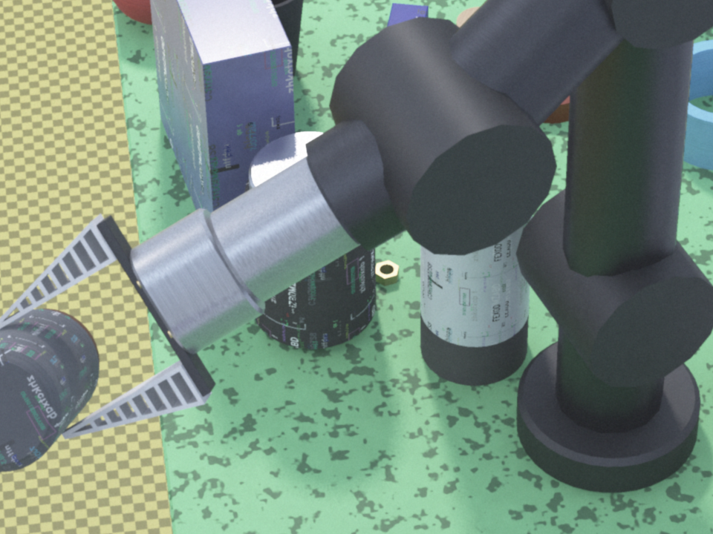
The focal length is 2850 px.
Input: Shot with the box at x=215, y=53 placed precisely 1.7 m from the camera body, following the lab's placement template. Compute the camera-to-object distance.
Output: 1.7 m
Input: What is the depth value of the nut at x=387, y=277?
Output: 1.79 m
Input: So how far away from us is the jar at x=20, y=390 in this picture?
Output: 1.4 m
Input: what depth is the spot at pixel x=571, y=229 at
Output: 1.57 m
